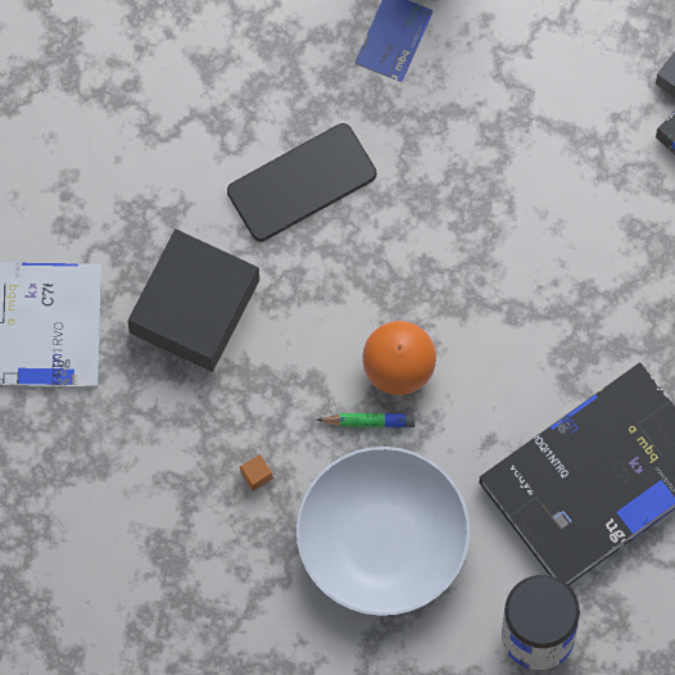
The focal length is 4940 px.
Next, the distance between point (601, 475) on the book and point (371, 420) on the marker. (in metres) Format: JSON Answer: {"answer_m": 0.24}
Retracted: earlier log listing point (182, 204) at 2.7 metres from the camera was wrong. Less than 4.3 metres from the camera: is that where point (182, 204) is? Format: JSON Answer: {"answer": false}
